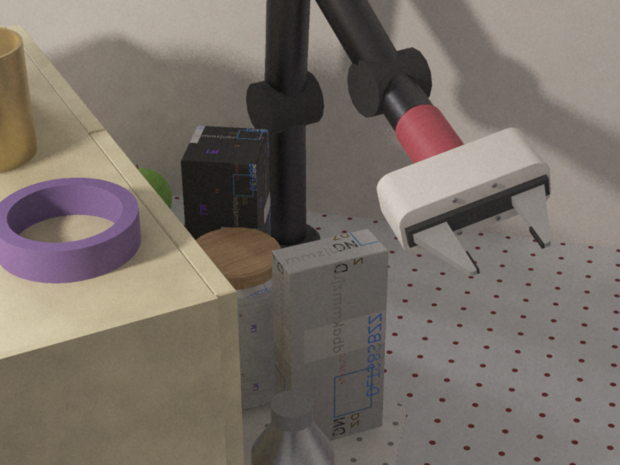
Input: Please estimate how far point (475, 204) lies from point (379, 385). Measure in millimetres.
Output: They're about 180 millimetres apart.
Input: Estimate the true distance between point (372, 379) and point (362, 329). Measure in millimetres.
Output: It comes to 56 millimetres.
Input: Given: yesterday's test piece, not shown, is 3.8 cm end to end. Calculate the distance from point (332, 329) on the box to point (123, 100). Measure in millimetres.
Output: They're about 503 millimetres apart.
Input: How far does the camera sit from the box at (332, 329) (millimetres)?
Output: Its depth is about 968 millimetres.
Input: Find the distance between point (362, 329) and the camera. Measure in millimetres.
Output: Looks like 981 millimetres.
